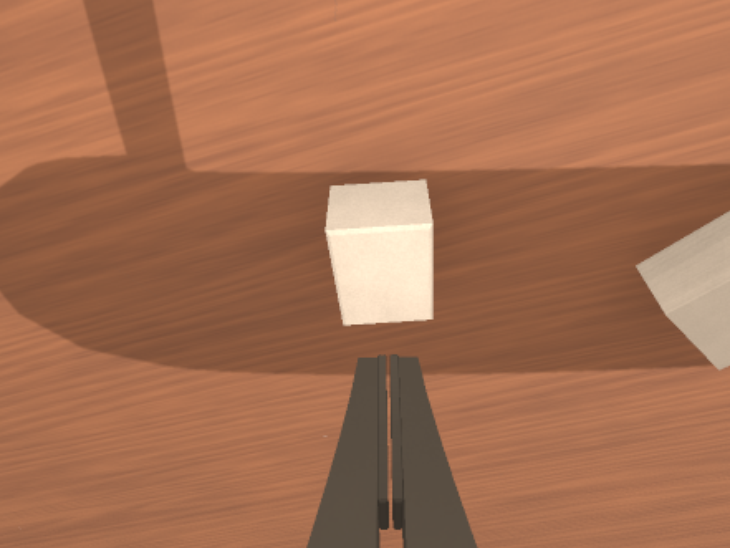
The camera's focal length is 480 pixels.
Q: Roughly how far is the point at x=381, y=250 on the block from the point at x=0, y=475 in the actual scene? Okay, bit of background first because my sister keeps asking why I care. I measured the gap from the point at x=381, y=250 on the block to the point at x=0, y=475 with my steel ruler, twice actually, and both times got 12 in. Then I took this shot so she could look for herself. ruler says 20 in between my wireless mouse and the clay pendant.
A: 12 in
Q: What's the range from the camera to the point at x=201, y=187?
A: 6.5 in
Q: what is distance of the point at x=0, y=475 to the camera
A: 12.3 in
